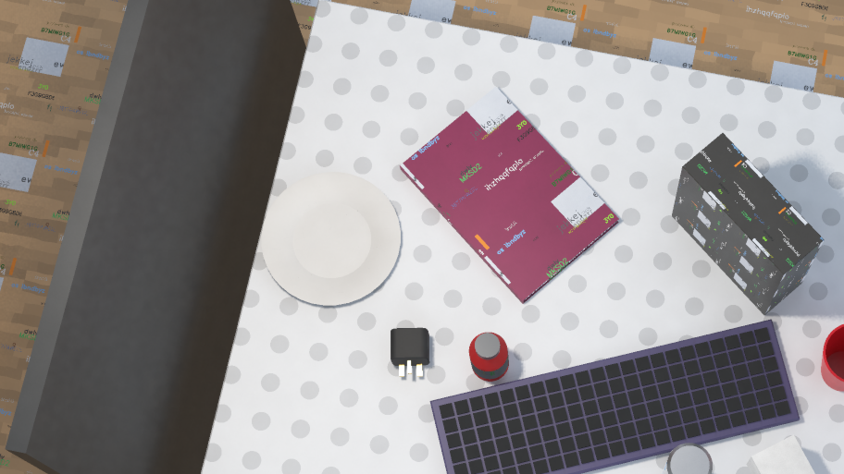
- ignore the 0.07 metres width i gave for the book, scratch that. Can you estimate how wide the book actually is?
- 0.16 metres
